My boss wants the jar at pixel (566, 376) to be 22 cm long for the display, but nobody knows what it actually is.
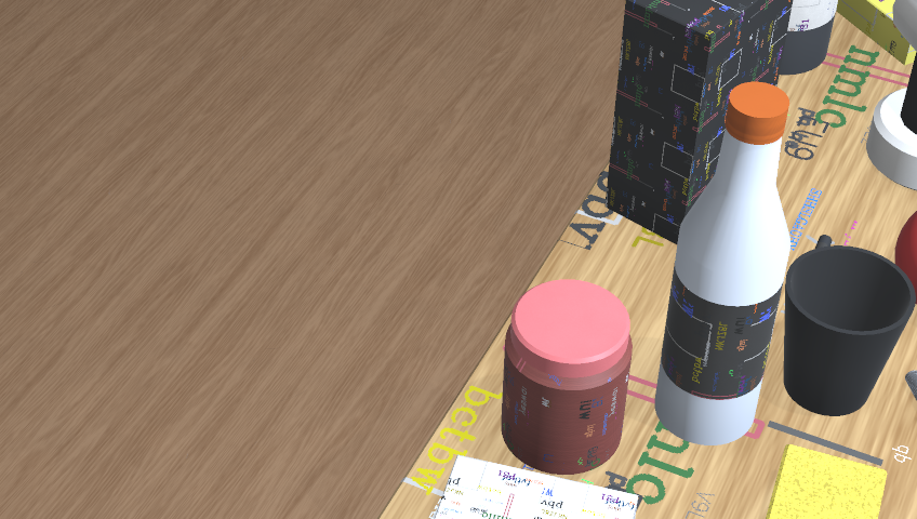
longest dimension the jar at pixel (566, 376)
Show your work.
Depth ≈ 89.4 cm
Opposite edges: (559, 474), (573, 280)
Size in the image = √((573 - 559)² + (474 - 280)²) = 195 px
Focal length ≈ 1590 px
True size = depth × size in the image / focal length = 89.4 × 195 / 1590 = 11.0 cm
